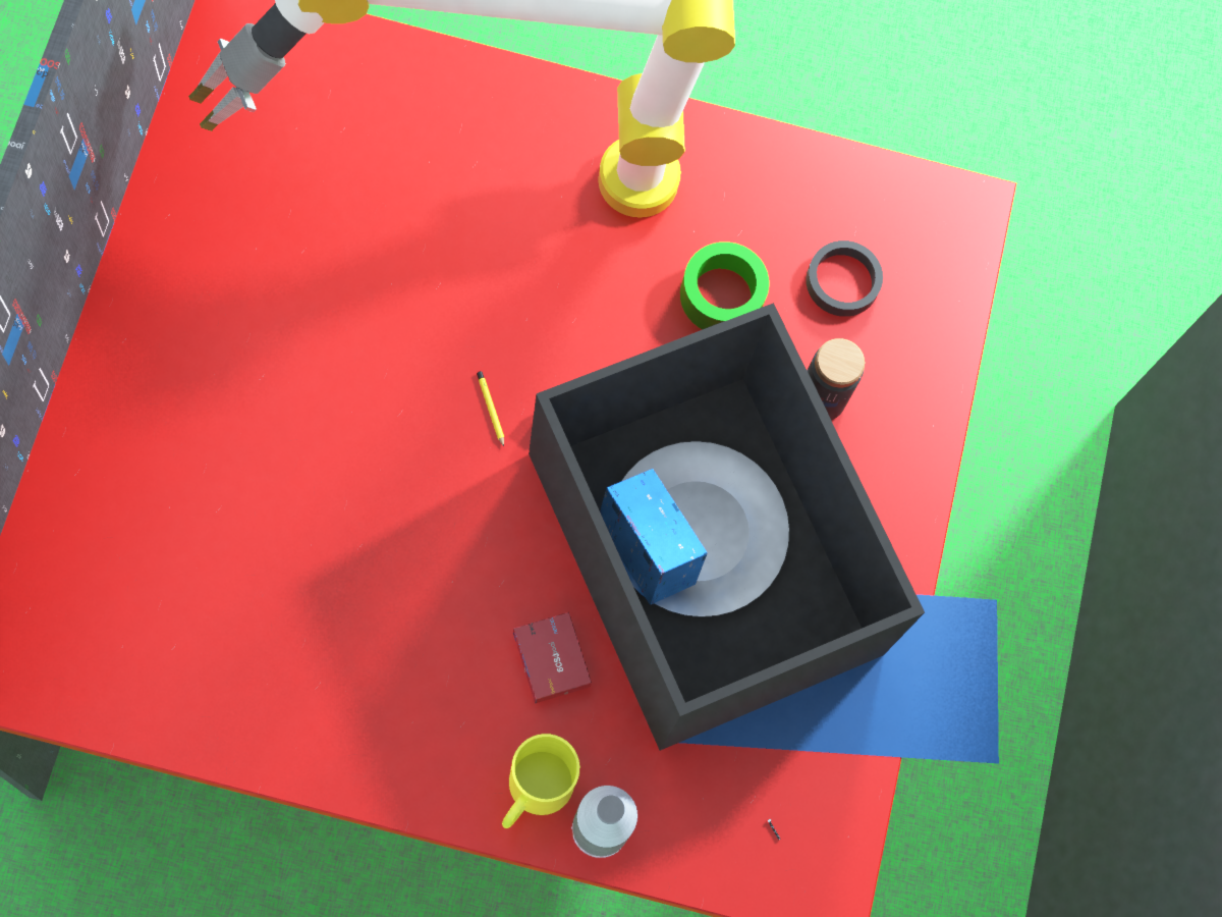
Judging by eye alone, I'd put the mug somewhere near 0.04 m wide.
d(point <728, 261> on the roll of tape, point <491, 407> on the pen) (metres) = 0.36
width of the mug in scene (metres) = 0.08
